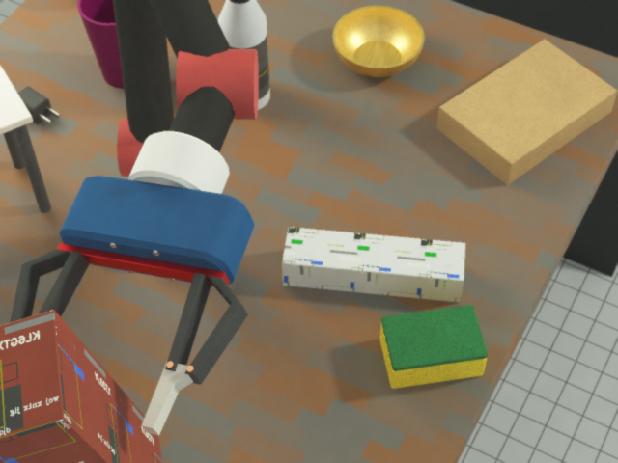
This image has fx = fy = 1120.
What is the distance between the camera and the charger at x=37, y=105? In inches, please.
49 inches
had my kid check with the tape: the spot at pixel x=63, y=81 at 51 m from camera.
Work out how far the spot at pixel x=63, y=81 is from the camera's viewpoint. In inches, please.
It looks closer to 51.4 inches, so I'd double-check that 51 m.
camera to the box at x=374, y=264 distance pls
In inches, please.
43 inches
